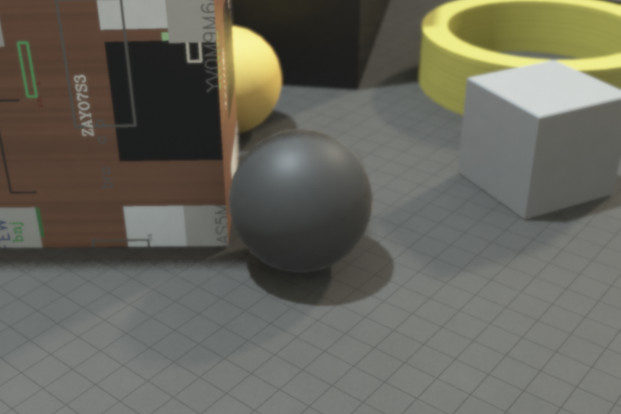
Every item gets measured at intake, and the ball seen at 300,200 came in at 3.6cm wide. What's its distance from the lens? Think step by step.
Actual size ≈ 3.6 cm (your figure)
Edges: (229, 200), (371, 200)
Apparent size = 371 - 229 = 142 px
Focal length ≈ 840 px
Depth = focal length * actual size / apparent size = 840 * 3.6 / 142 = 21.3 cm
